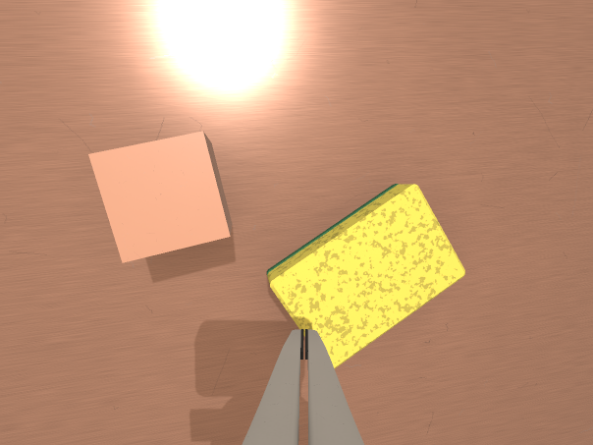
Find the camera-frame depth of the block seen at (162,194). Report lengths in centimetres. 15 cm
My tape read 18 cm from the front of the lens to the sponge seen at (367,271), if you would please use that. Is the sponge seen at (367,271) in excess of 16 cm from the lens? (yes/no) yes
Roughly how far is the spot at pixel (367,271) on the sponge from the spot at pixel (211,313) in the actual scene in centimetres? 9 cm
